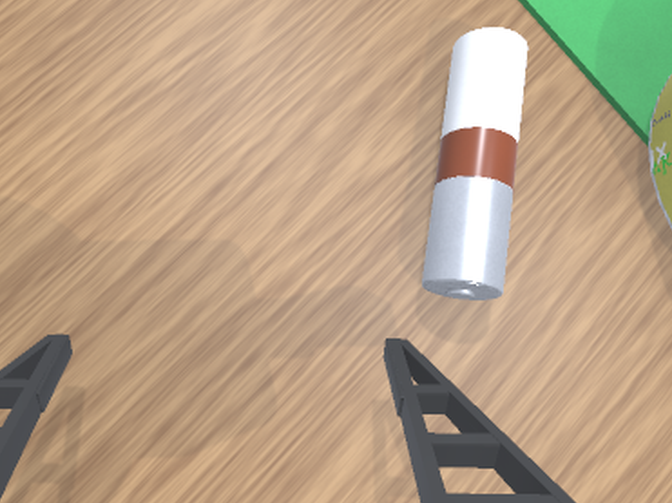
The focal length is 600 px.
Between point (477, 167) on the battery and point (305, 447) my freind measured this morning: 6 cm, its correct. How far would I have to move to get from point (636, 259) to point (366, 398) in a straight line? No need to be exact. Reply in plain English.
6 cm
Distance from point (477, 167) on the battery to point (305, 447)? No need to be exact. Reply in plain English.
Based on your figure, 6 cm.
